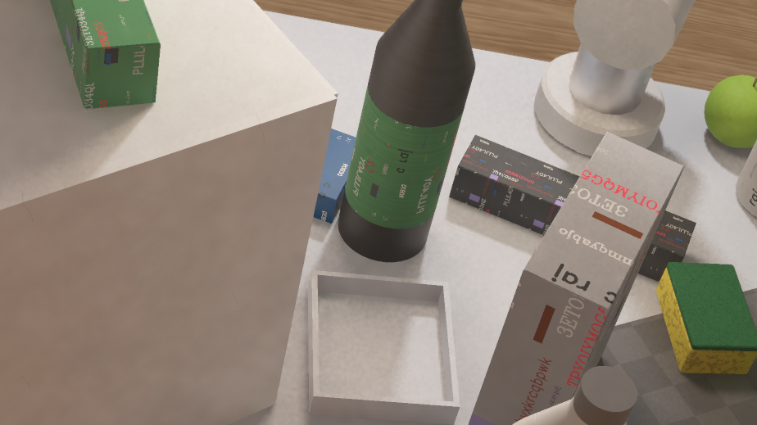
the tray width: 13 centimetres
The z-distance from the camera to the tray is 135.7 centimetres.
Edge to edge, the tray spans 13 centimetres.
